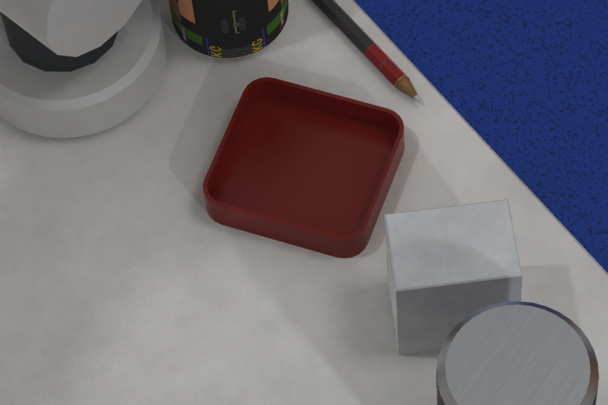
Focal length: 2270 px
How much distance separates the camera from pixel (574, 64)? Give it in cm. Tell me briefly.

Estimated at 202.6 centimeters.

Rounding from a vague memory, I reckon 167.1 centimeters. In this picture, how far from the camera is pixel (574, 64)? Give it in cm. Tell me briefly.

Roughly 202.6 centimeters.

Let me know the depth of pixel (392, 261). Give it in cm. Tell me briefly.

Approximately 111.6 centimeters.

